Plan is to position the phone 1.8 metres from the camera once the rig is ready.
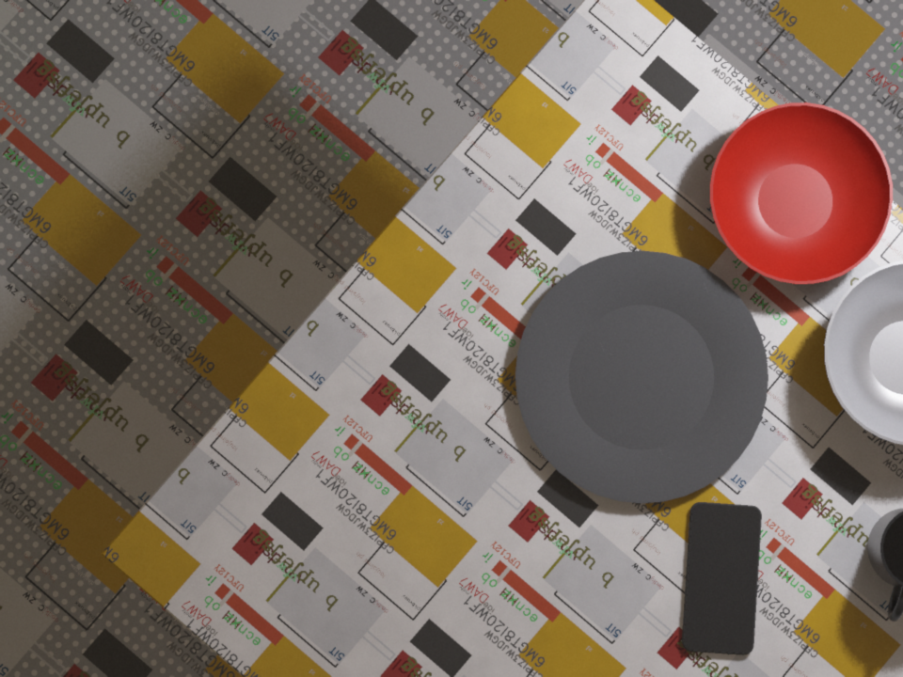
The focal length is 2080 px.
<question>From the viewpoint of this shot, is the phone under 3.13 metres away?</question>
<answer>Yes.</answer>
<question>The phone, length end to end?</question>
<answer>0.16 metres.</answer>
